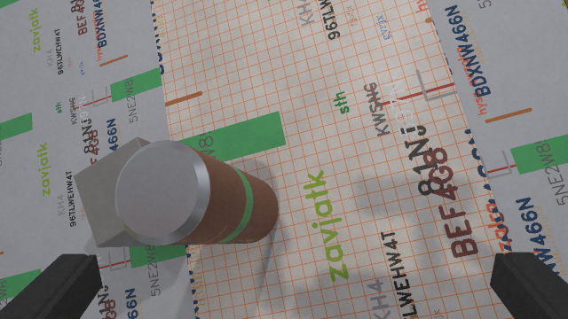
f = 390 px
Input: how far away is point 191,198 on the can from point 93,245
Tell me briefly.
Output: approx 214 millimetres
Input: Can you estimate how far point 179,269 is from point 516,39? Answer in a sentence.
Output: That's roughly 318 millimetres.
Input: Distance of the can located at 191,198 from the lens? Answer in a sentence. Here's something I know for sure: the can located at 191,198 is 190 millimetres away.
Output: It's 190 millimetres, as stated.
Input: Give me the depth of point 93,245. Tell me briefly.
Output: 356 millimetres from the camera.
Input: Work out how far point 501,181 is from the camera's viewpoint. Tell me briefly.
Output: Depth: 282 millimetres.
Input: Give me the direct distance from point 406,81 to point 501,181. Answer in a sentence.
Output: I get 102 millimetres.
